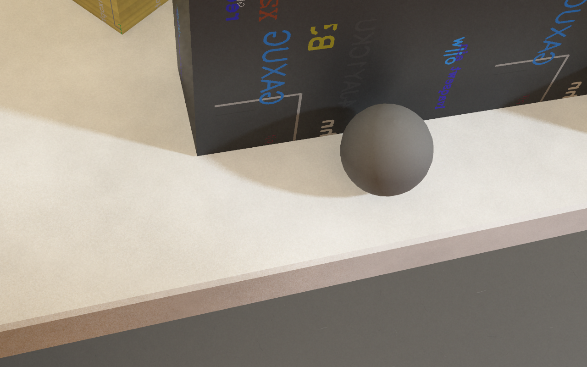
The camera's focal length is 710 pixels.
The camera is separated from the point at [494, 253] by 50 inches.
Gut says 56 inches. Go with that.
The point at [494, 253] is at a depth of 50 inches.
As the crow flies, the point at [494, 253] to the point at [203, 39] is 43 inches.
